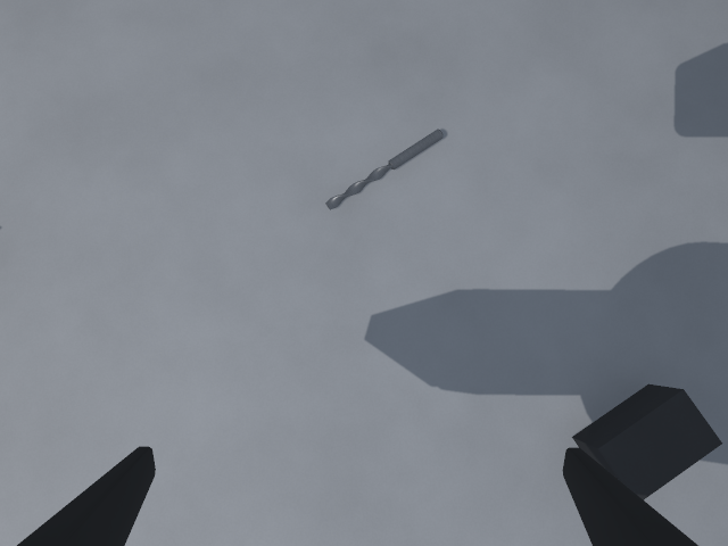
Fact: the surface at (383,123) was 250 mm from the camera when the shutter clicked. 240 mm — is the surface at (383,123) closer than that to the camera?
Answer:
No
